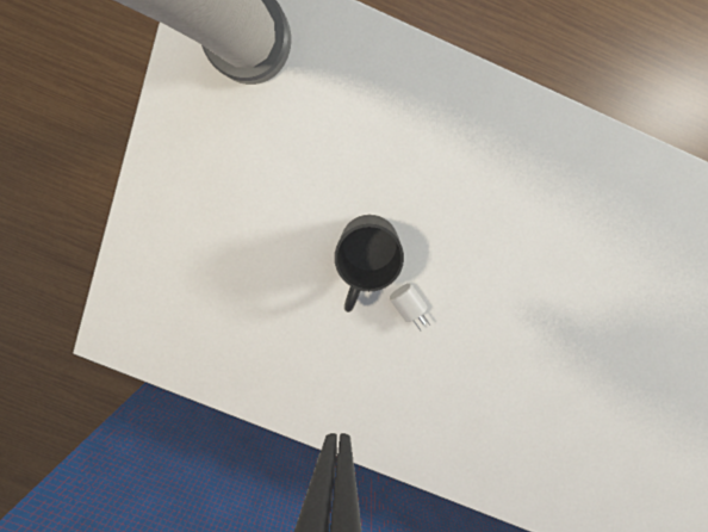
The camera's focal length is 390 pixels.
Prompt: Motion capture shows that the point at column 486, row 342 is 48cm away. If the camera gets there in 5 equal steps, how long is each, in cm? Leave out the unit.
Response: 9.6

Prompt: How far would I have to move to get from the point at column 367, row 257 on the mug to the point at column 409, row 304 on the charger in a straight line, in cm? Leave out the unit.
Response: 7.3

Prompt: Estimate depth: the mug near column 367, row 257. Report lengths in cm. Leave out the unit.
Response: 45.6

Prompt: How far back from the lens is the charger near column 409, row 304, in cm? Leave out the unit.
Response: 44.2

